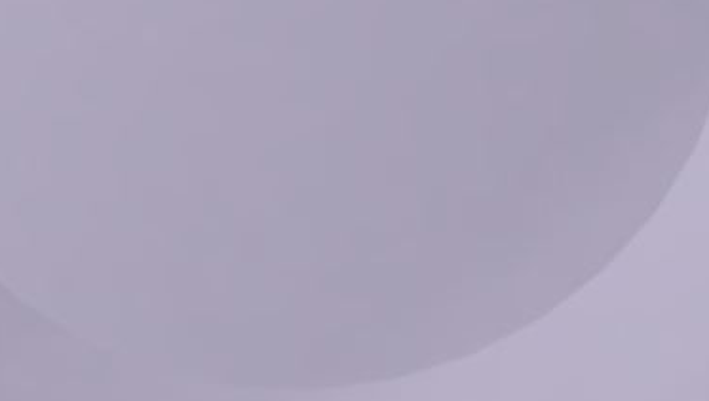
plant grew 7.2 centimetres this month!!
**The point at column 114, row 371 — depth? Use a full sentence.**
Along the camera's viewing axis, the point at column 114, row 371 is 45.7 centimetres out.

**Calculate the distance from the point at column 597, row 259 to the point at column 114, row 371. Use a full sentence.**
The vector from the point at column 597, row 259 to the point at column 114, row 371 has a length of 7.4 centimetres.

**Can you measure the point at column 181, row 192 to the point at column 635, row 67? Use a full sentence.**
In the real scene, the point at column 181, row 192 and the point at column 635, row 67 are separated by 7.2 centimetres, point to point.

